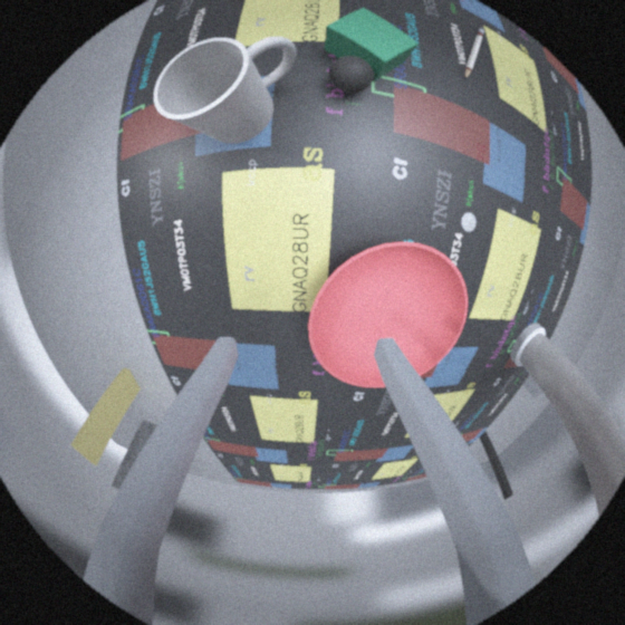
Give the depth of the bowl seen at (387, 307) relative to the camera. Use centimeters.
24.1
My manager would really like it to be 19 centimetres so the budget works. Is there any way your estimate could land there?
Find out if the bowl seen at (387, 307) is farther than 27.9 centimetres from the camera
No.
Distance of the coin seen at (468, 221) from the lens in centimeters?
18.8
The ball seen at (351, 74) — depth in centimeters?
9.9
